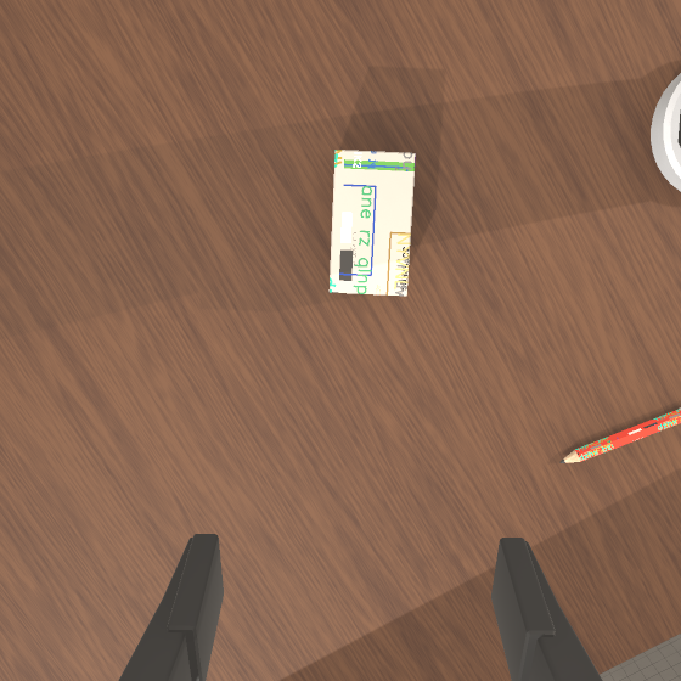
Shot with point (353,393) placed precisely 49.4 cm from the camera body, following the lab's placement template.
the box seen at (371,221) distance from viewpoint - 41.8 cm.
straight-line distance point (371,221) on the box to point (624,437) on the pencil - 24.9 cm.
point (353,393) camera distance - 49.4 cm.
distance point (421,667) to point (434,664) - 1.1 cm.
